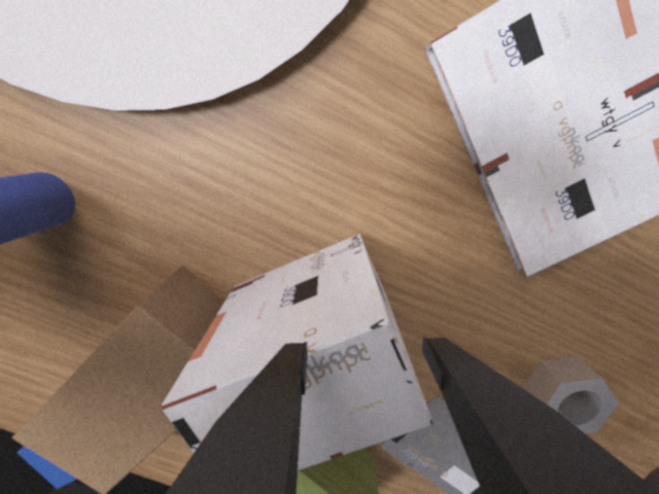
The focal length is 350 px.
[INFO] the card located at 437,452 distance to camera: 0.24 m
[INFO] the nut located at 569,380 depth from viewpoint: 0.2 m
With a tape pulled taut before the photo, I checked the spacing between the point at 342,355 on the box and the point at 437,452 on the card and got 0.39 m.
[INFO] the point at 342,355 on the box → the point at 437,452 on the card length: 0.39 m
